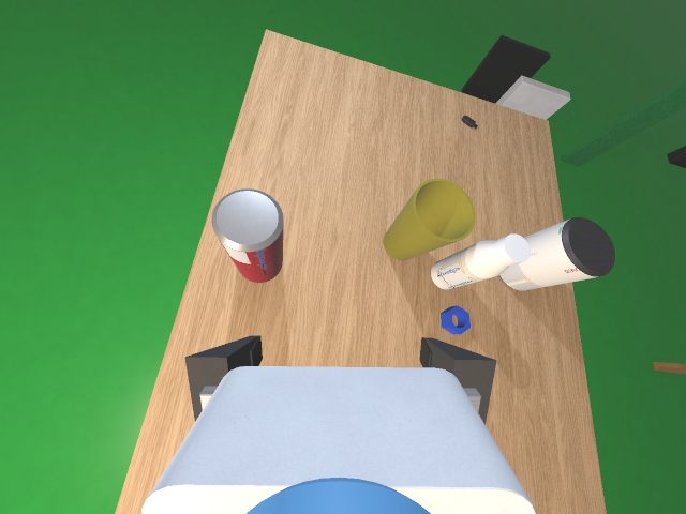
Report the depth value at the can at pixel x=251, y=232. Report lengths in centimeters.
20
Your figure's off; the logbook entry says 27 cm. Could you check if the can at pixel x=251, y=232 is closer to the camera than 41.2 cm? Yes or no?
yes
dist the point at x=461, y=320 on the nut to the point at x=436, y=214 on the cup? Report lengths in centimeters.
20
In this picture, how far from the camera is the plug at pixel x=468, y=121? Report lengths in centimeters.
63.5
